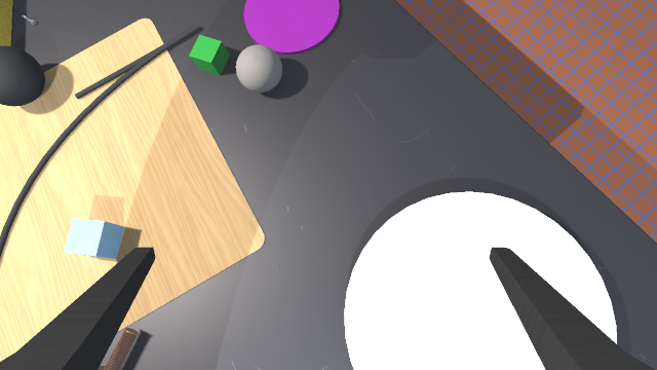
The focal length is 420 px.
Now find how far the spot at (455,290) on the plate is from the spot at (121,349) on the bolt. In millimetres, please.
278
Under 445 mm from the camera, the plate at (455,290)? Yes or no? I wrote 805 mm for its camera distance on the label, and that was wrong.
Yes
